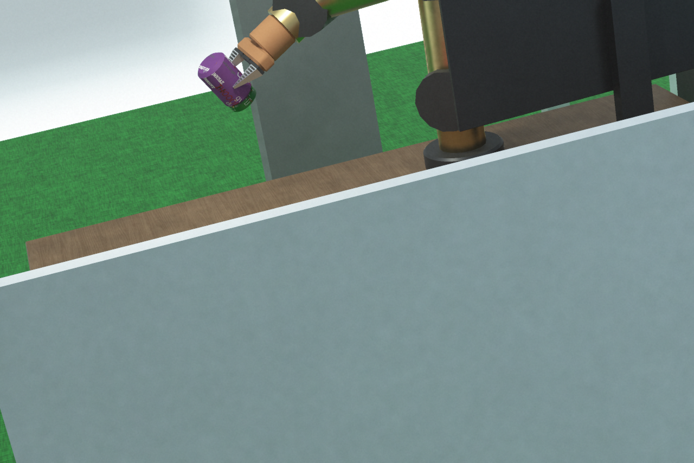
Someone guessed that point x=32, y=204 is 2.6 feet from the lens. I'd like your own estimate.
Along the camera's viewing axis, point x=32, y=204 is 17.9 feet out.
